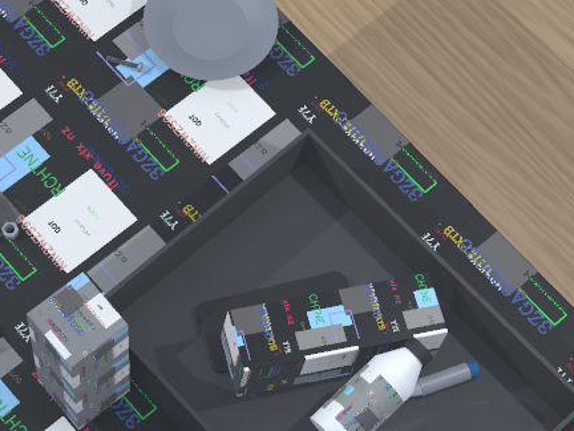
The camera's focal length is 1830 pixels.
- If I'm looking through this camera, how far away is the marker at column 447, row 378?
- 6.1 ft from the camera.
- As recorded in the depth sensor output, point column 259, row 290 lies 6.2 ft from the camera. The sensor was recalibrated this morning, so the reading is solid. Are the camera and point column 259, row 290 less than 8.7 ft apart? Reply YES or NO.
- YES
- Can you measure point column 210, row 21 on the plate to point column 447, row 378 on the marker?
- Straight line: 1.6 ft.
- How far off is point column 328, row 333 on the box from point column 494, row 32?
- I get 3.5 ft.
